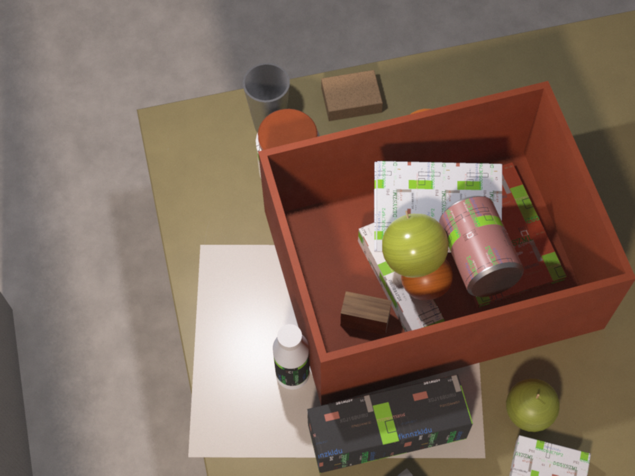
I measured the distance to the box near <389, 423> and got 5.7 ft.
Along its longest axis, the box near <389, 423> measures 0.8 ft.
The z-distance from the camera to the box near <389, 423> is 5.7 ft.
